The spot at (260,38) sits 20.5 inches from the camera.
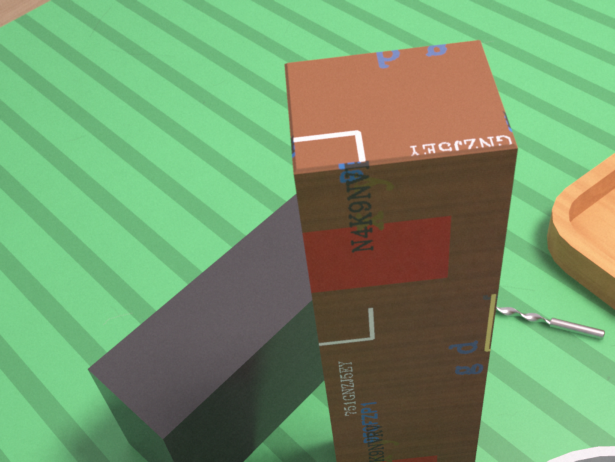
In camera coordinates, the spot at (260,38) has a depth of 20.5 inches.
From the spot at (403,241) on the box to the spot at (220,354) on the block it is 5.1 inches.
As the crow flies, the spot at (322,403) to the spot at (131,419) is 3.4 inches.
